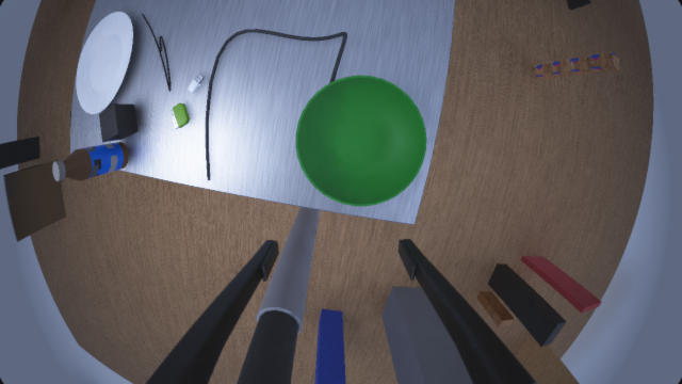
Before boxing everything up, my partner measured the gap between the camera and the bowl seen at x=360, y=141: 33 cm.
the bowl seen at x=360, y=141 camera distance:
33 cm.
